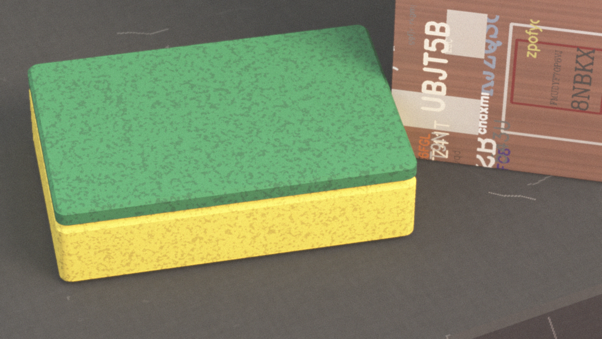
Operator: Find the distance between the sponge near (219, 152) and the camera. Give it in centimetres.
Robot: approximately 69.2 cm
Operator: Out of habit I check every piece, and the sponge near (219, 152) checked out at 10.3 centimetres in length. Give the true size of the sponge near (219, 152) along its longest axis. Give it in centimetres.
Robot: 10.3 cm
